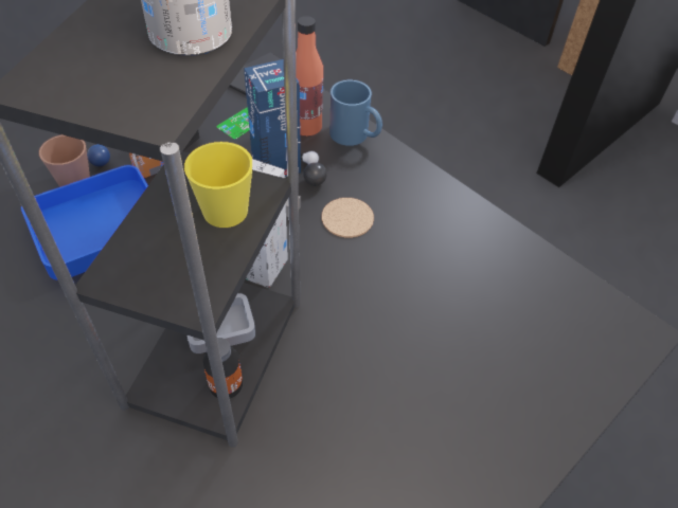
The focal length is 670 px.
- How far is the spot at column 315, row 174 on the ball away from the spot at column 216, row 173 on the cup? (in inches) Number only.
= 16.2
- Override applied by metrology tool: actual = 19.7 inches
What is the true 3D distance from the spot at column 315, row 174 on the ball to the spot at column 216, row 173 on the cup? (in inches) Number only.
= 19.7
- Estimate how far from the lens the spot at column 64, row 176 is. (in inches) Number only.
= 54.9
